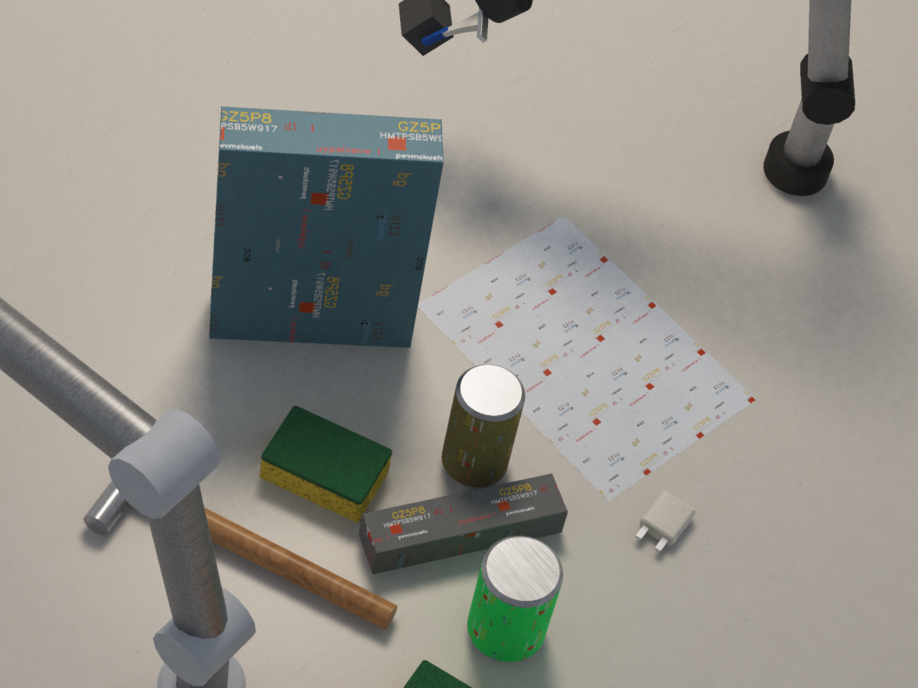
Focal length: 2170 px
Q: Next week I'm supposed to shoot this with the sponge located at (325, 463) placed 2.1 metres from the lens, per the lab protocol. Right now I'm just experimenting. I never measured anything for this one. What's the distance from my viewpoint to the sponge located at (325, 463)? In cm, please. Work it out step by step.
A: Real span ≈ 11.2 cm
Endpoints: (272, 438), (378, 488)
Span in the image = sqrt((378 - 272)^2 + (488 - 438)^2) = 117 px
Depth = focal length * real span / span in the image = 2170 * 11.2 / 117 = 207.7 cm
